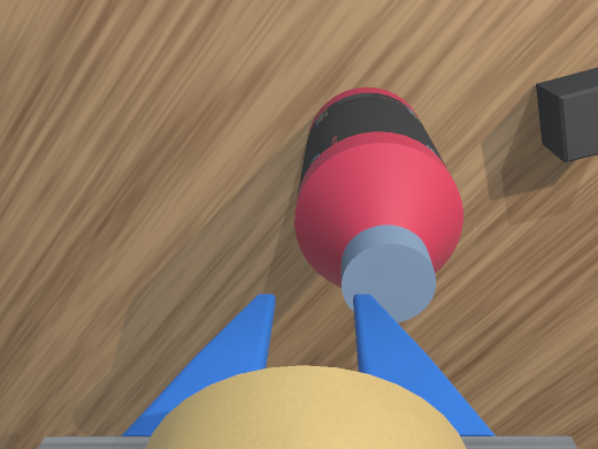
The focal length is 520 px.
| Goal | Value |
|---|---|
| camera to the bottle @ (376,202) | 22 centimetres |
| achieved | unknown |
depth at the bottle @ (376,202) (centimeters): 17.6
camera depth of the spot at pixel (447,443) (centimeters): 8.5
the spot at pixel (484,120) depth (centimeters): 28.2
